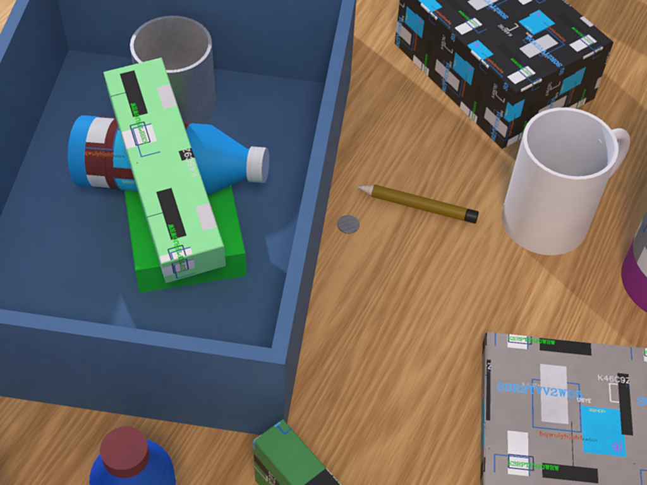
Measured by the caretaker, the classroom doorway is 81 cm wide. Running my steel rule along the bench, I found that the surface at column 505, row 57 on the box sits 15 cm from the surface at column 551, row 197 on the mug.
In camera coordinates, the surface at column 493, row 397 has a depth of 77 cm.
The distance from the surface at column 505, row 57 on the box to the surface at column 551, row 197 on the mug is 15 cm.
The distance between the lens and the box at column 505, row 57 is 89 cm.
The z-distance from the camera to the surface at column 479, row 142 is 93 cm.
